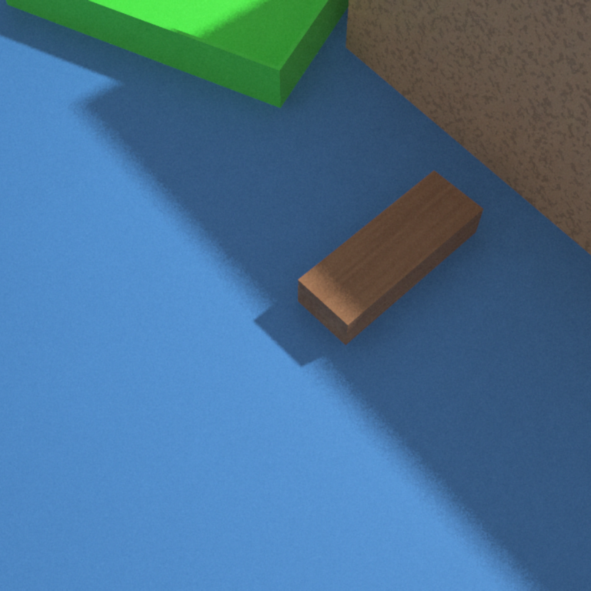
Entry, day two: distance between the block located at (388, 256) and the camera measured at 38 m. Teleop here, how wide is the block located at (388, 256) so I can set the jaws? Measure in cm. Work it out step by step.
38 m can't be right, so I'll go by the picture.
Distance from the camera ≈ 38.3 cm
Opposite edges: (365, 225), (416, 284)
Size in the image = √((416 - 365)² + (284 - 225)²) = 78 px
Focal length ≈ 850 px
Real size = distance from the camera × size in the image / focal length = 38.3 × 78 / 850 = 3.5 cm
